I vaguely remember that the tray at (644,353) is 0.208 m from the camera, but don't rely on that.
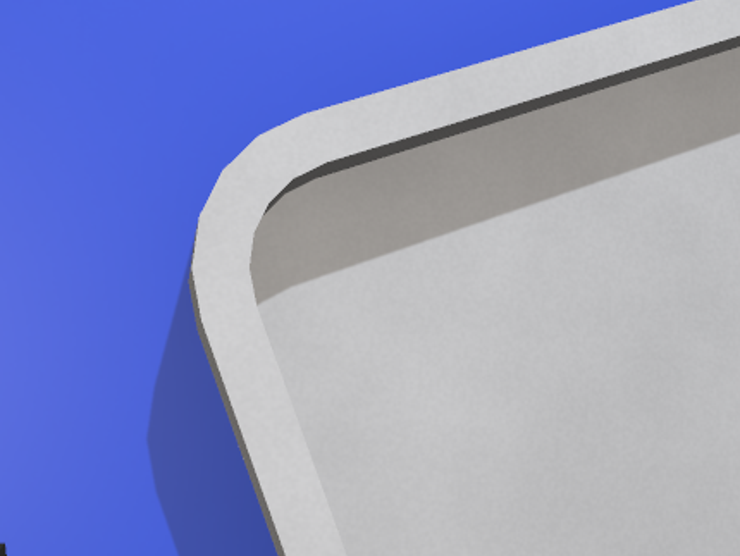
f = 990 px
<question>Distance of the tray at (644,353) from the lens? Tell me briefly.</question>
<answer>I'd say 0.152 m.</answer>
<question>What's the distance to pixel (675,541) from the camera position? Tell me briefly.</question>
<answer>Depth: 0.148 m.</answer>
